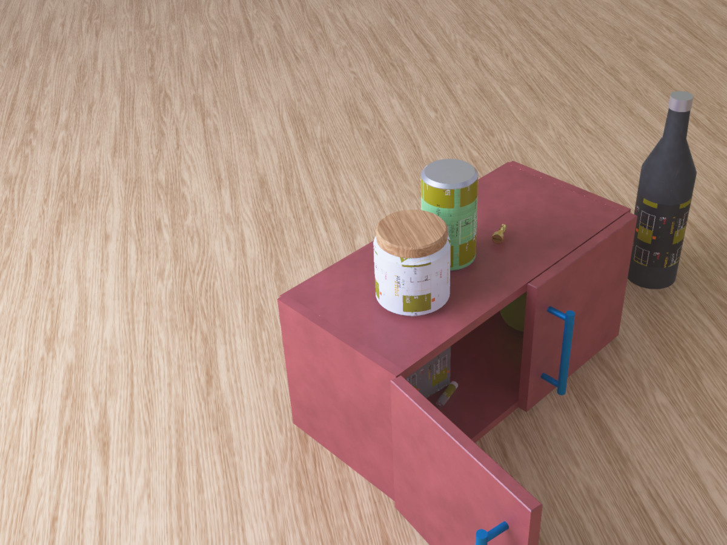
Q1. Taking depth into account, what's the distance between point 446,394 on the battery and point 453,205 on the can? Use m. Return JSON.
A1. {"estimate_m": 0.279}

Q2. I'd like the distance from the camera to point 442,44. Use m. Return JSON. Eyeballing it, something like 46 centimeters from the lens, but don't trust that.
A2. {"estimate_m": 2.179}

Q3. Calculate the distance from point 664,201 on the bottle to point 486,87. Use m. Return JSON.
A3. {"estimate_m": 0.773}

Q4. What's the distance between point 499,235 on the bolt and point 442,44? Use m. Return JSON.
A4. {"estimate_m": 1.175}

